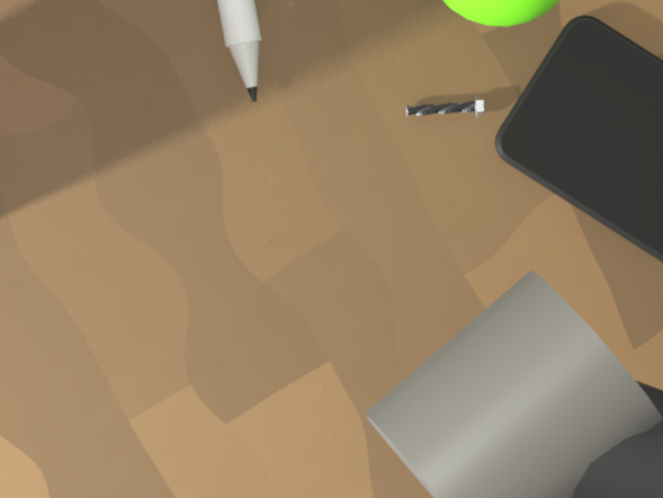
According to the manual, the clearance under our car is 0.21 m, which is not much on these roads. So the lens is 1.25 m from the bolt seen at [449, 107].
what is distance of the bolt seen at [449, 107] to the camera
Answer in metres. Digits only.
1.25
